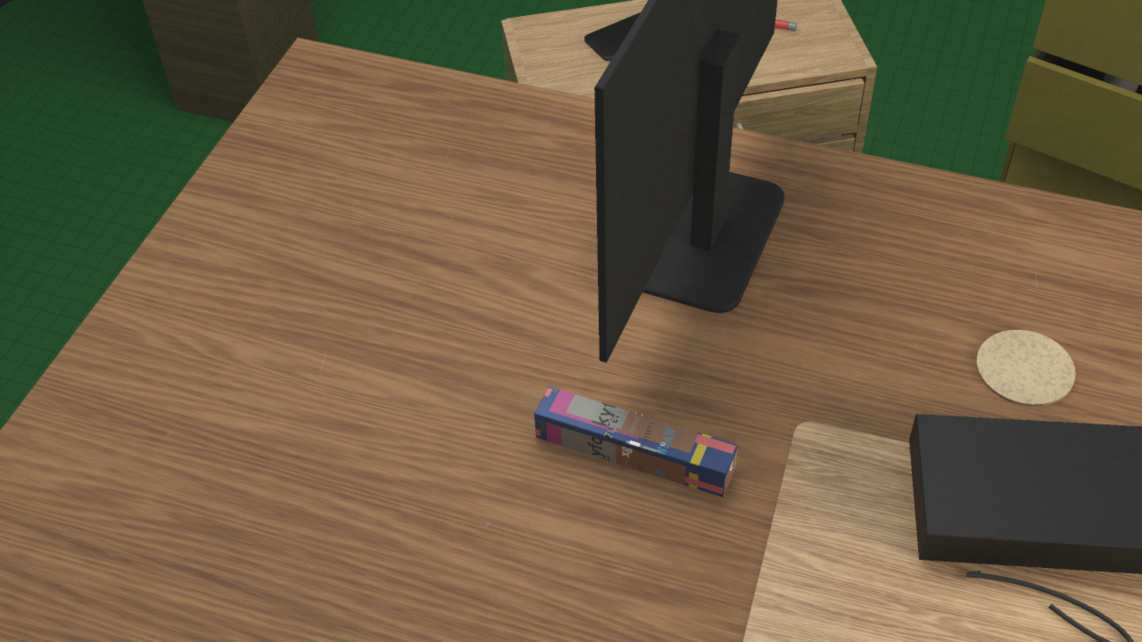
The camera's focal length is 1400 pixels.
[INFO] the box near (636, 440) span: 0.7 feet
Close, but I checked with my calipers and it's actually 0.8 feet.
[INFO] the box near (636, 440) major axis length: 0.8 feet
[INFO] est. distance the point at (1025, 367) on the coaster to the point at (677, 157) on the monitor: 1.7 feet
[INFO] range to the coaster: 5.7 feet
